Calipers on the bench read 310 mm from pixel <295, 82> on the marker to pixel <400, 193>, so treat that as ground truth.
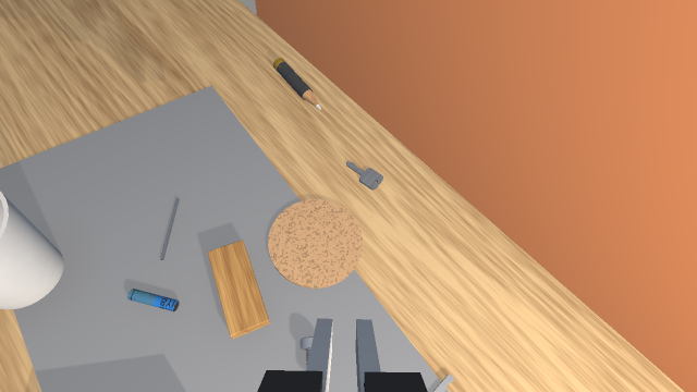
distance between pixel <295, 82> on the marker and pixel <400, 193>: 310 mm
